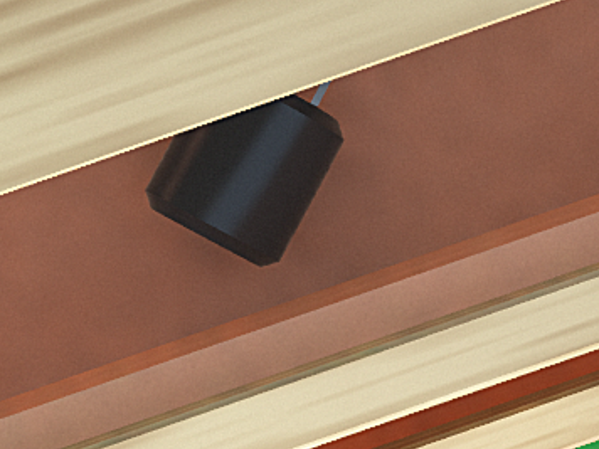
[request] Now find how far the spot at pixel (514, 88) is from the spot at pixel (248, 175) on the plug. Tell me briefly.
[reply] Close to 2.6 inches.
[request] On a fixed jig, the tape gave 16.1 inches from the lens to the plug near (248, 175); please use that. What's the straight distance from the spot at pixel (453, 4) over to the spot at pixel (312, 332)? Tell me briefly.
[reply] It comes to 2.4 inches.
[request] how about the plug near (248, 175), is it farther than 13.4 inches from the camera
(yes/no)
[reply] yes
